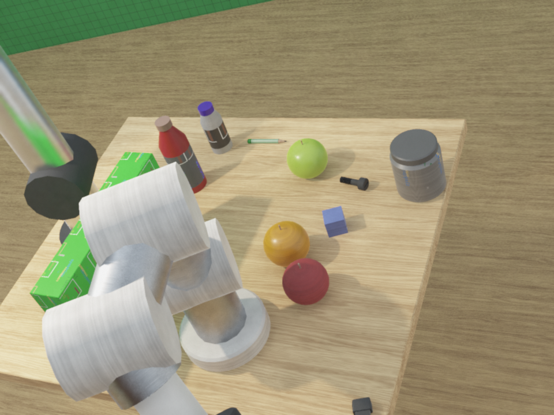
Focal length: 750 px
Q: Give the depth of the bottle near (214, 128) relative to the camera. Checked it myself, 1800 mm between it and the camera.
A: 1800 mm
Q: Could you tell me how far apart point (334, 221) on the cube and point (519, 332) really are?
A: roughly 1226 mm
